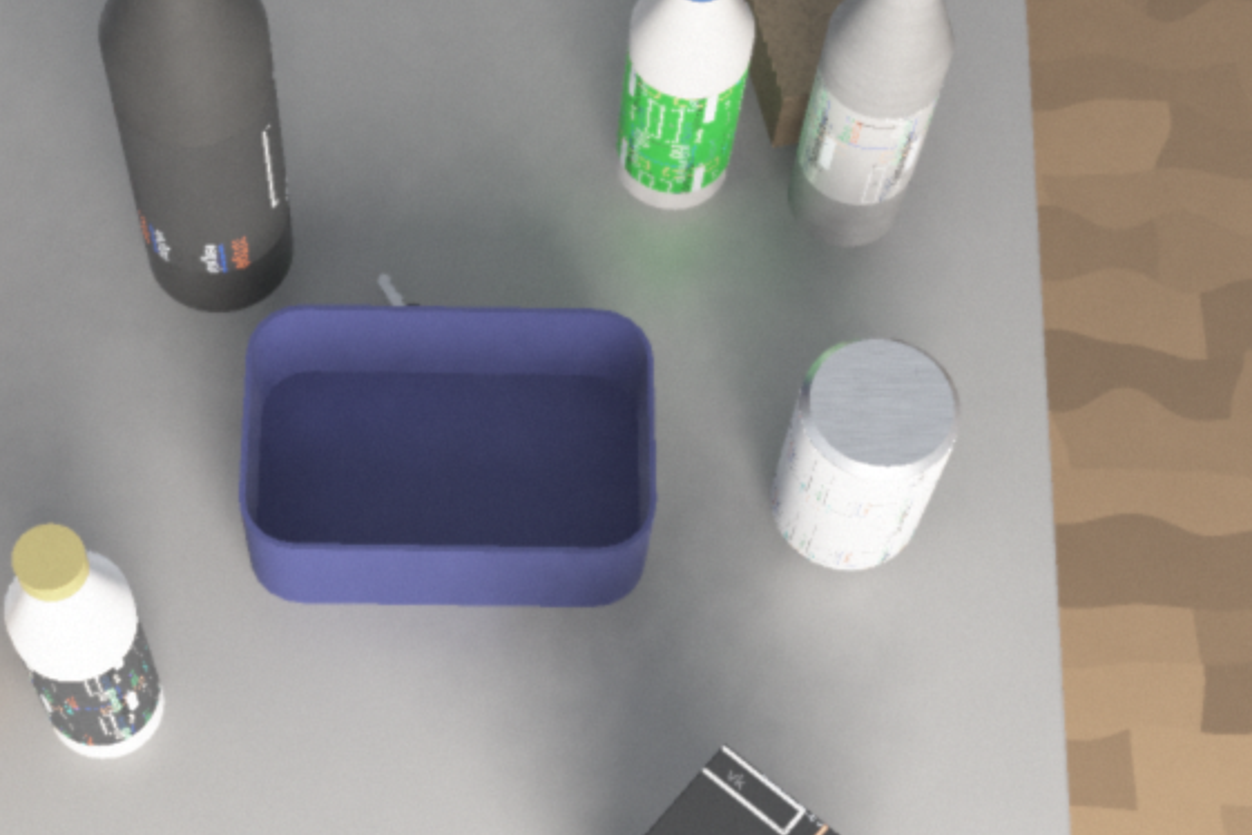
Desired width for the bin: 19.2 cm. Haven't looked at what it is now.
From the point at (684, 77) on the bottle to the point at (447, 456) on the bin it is 21.7 cm.
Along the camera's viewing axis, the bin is 115.9 cm out.
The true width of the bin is 20.3 cm.
